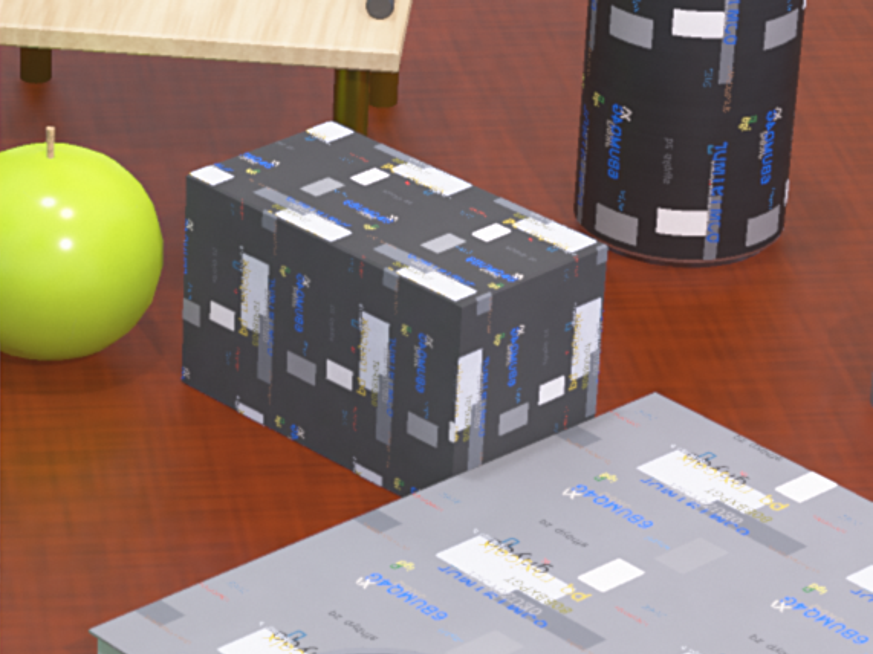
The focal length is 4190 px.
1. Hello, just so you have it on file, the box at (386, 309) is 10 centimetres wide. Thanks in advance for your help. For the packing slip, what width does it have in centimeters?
10 cm
